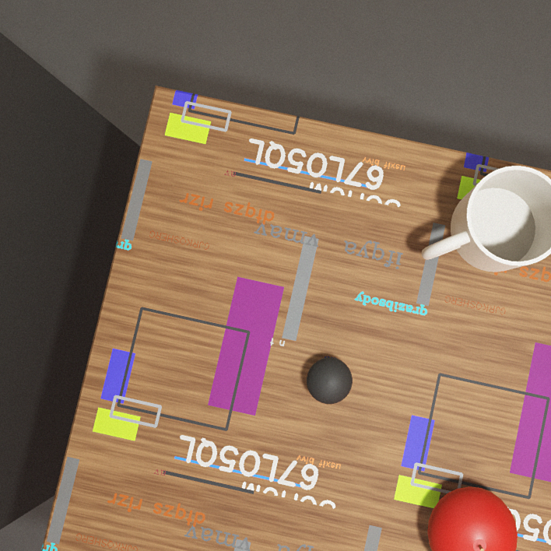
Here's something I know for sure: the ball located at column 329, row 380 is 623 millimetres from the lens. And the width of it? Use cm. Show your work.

Depth ≈ 62.3 cm (from the question)
Edges: (307, 380), (352, 380)
Size in pixels = 352 - 307 = 45 px
Focal length ≈ 740 px
Real size = depth × size in pixels / focal length = 62.3 × 45 / 740 = 3.8 cm
